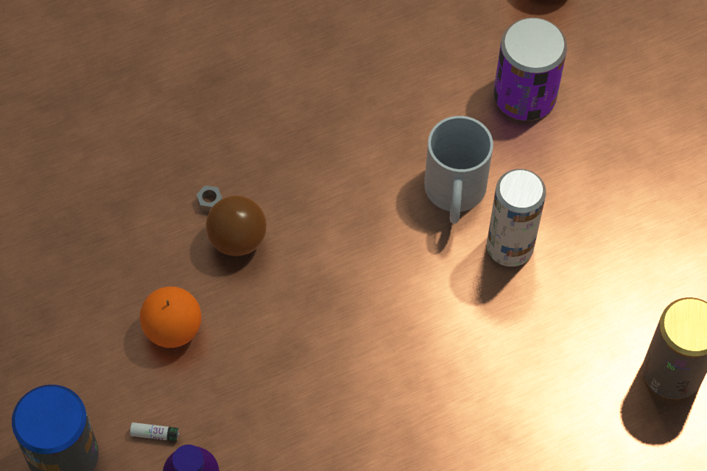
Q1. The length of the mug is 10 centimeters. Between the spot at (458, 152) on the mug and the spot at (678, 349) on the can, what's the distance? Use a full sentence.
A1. The straight-line distance between the spot at (458, 152) on the mug and the spot at (678, 349) on the can is 34 centimeters.

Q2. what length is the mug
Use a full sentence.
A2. The overall length of the mug works out to 10 centimeters.

